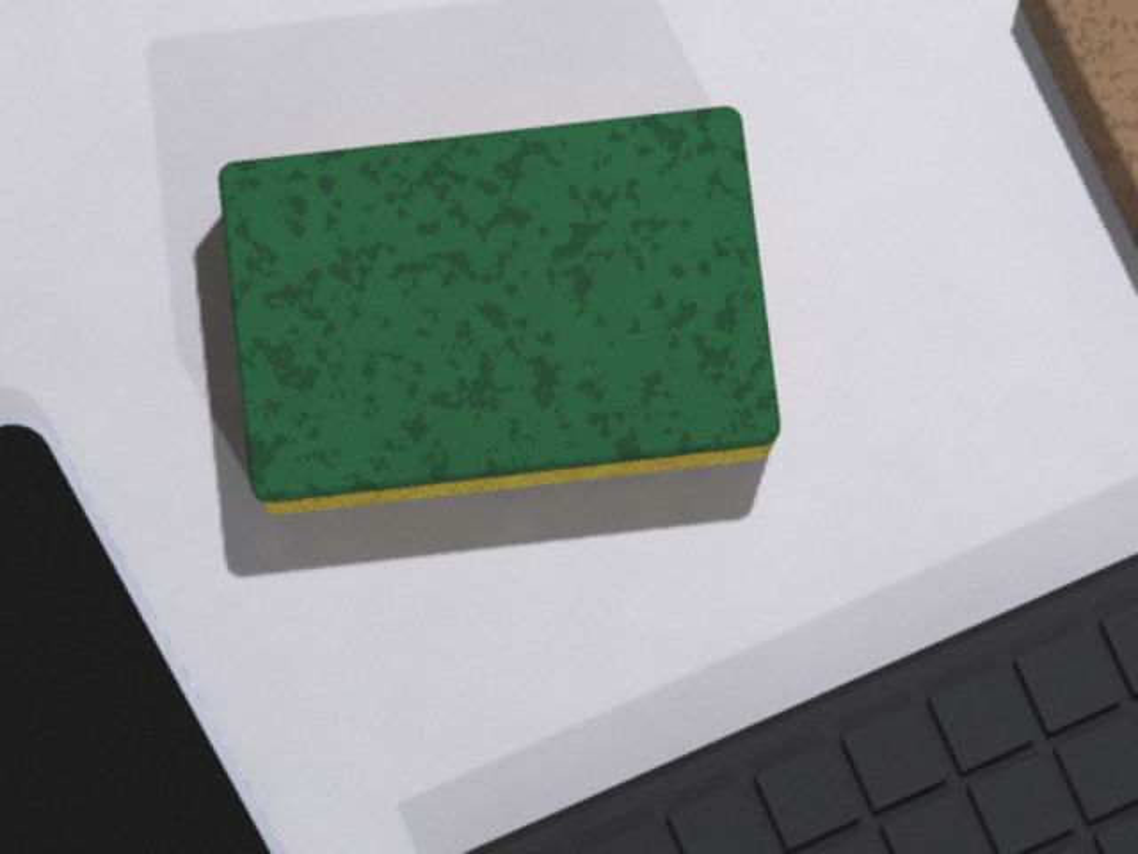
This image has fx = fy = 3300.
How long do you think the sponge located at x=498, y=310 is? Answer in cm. 10.5
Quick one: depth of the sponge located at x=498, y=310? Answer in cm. 65.5
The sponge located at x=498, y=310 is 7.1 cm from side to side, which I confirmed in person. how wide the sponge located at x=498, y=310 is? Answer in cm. 7.1
